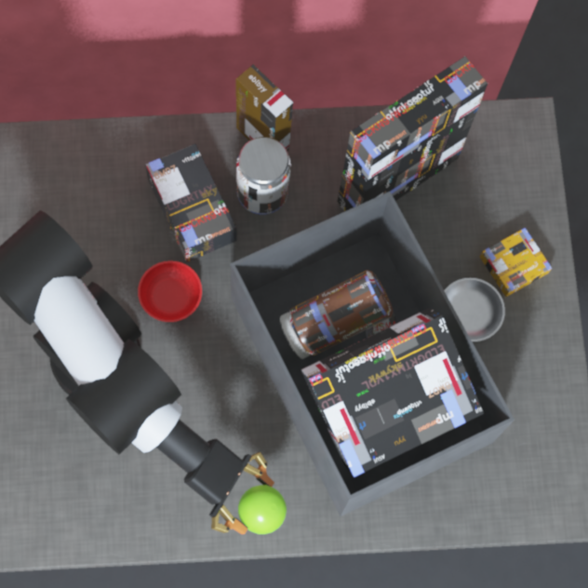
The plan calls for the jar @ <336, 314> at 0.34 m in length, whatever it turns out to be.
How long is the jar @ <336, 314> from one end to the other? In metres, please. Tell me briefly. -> About 0.16 m.
